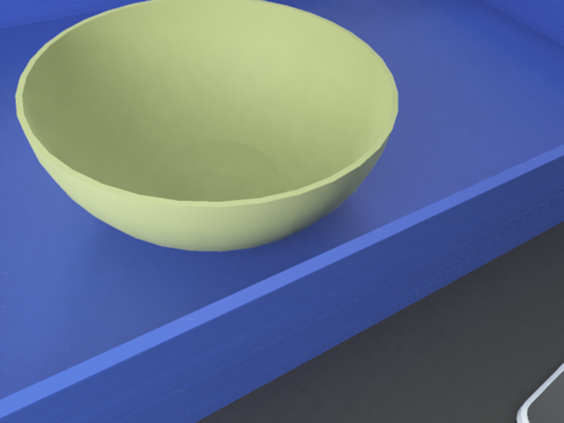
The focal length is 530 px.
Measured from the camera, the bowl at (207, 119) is 37 centimetres away.
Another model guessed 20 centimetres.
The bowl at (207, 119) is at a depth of 37 centimetres.
